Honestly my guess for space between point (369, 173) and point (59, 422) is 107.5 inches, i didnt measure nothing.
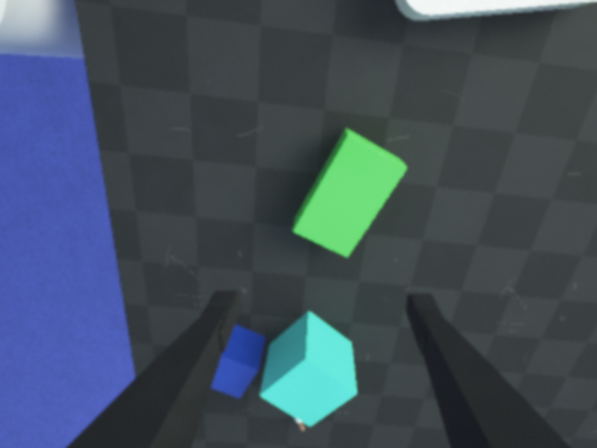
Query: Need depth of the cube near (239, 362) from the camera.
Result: 11 inches
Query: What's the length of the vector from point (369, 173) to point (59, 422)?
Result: 81.6 inches
